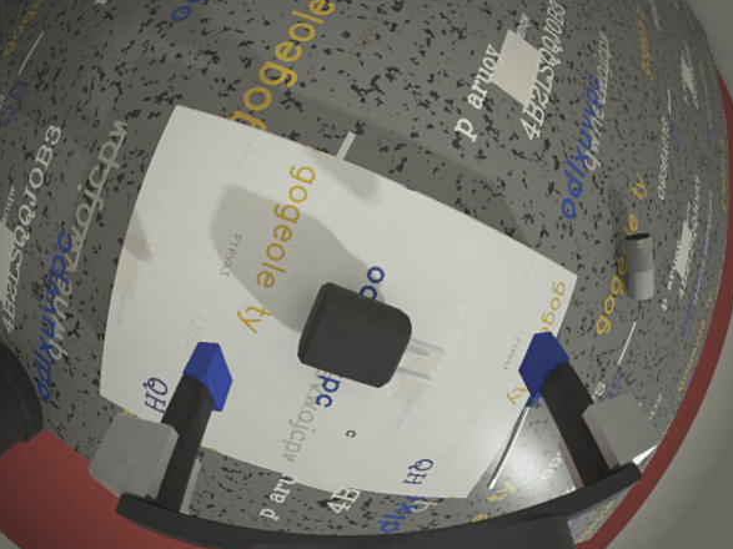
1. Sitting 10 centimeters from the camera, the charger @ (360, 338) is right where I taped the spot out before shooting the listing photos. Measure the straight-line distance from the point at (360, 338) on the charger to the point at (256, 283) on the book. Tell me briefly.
4.8 centimeters
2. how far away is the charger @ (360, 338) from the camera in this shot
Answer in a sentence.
The stated value is 10 centimeters.
